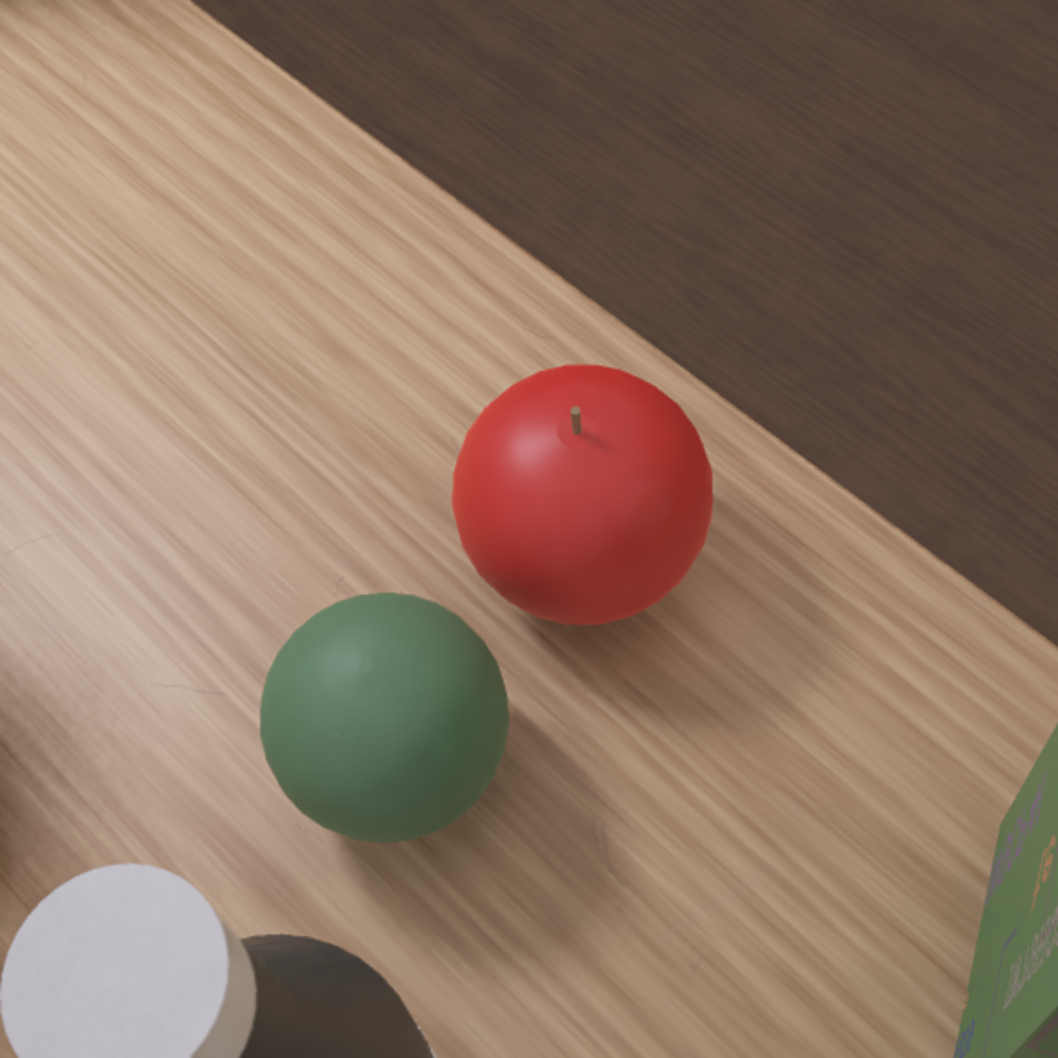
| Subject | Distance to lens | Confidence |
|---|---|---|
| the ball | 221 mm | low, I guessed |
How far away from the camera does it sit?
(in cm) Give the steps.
Actual span: about 6.4 cm
Edge pixels: (260, 718), (508, 718)
Apparent span = 508 - 260 = 248 px
Focal length: about 1650 px
Depth = focal length * actual span / apparent span = 1650 * 6.4 / 248 = 42.6 cm
